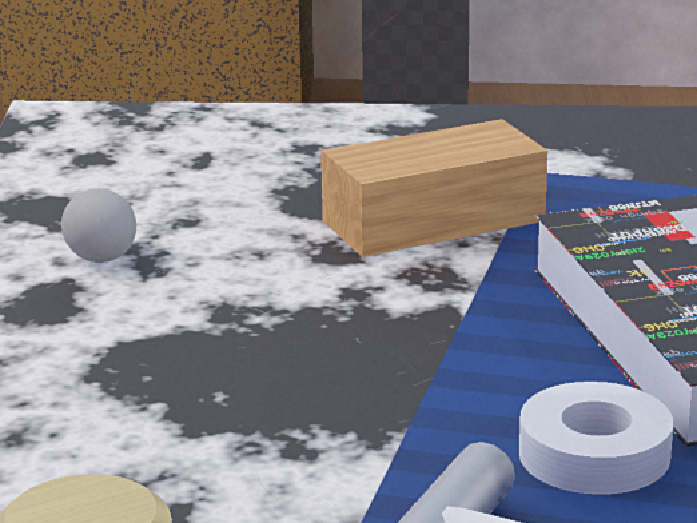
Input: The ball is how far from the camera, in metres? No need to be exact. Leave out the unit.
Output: 1.03
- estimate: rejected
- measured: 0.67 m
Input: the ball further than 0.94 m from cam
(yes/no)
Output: No
